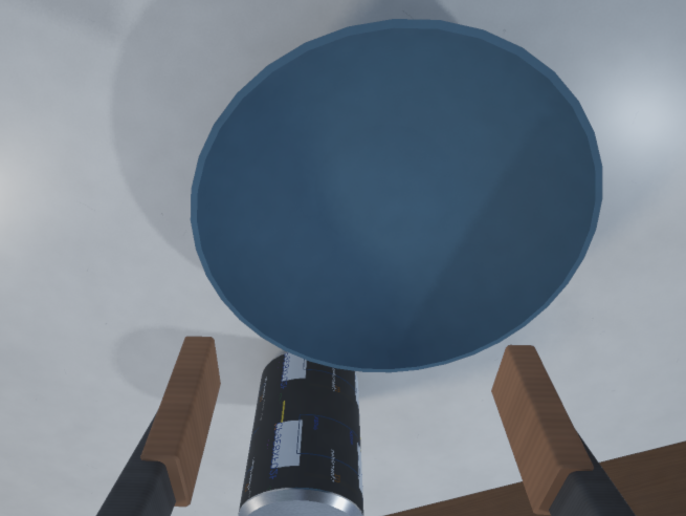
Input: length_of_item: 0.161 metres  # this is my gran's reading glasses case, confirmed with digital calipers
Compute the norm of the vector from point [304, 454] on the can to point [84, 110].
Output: They're about 0.222 metres apart.
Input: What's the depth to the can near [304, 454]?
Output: It's 0.269 metres away.
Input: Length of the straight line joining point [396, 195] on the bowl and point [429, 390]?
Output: Roughly 0.18 metres.
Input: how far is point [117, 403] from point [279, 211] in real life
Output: Approximately 0.238 metres.
